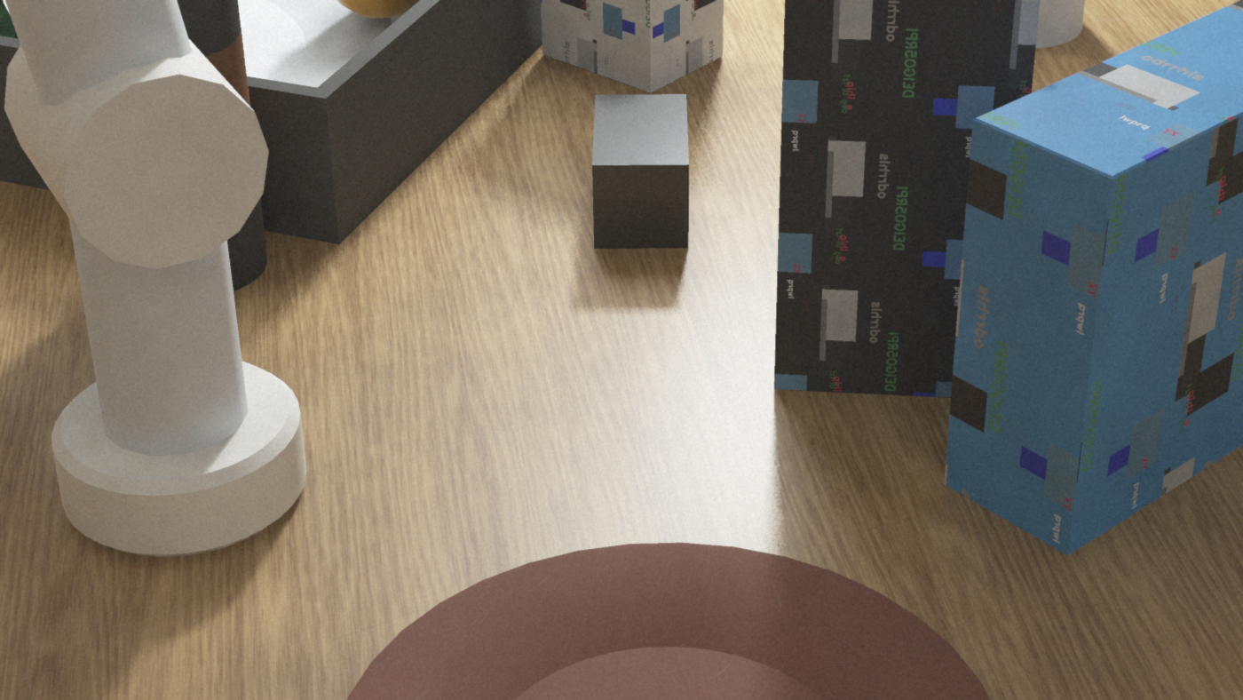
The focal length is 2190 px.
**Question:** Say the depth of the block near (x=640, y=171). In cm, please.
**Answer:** 99.3 cm or so.

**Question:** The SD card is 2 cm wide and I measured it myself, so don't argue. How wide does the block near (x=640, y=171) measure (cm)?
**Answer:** Looks like 4.4 cm.

